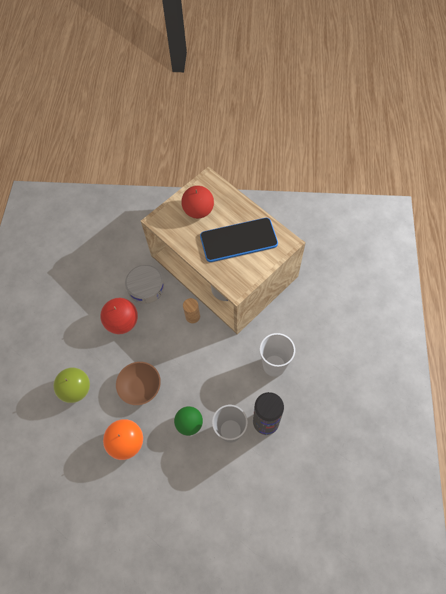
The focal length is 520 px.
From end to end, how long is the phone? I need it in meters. 0.15
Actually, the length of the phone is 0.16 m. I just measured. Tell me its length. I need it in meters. 0.16
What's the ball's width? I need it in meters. 0.058
